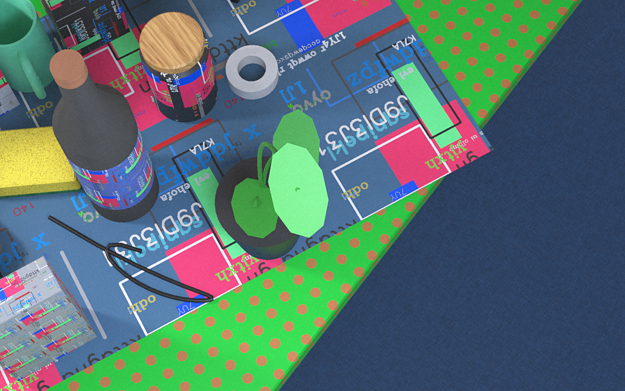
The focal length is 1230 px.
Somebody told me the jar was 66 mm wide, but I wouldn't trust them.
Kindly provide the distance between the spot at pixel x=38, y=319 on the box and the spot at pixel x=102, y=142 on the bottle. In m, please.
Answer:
0.177
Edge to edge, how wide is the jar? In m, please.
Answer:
0.07
